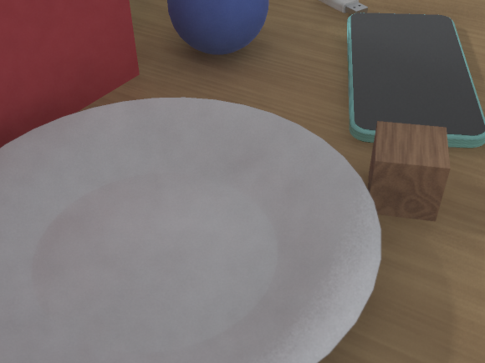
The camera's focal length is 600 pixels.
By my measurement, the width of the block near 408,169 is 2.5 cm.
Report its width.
2.5 cm, as you mentioned.

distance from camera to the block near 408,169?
The camera is 19.6 cm from the block near 408,169.

